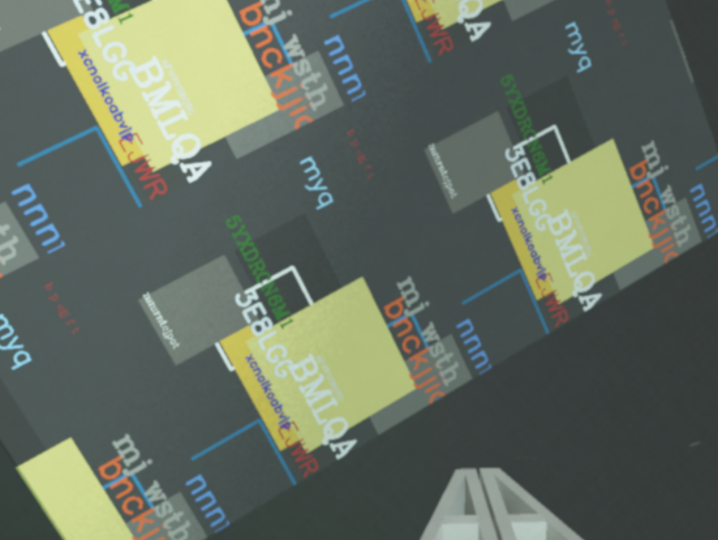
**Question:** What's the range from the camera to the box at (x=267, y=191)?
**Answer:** 18.1cm

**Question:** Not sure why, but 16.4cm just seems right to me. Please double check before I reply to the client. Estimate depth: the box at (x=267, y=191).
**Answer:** 18.1cm

